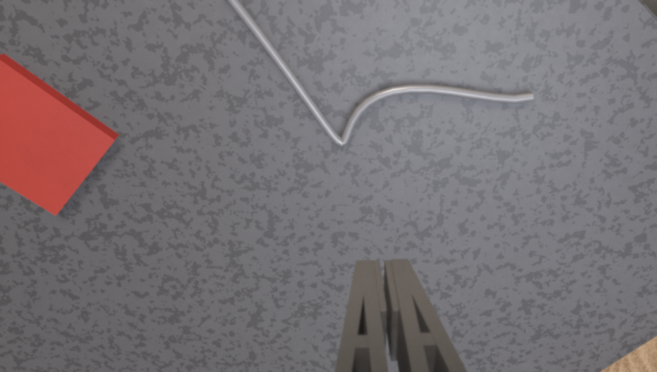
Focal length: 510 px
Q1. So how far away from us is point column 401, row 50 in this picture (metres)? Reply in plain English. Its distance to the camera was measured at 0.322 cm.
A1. About 0.322 m, going by the photo. Is 0.322 cm a typo?

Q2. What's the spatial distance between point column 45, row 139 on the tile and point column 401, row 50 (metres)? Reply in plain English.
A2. Just about 0.246 m.

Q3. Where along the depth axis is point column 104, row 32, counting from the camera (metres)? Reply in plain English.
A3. 0.316 m.

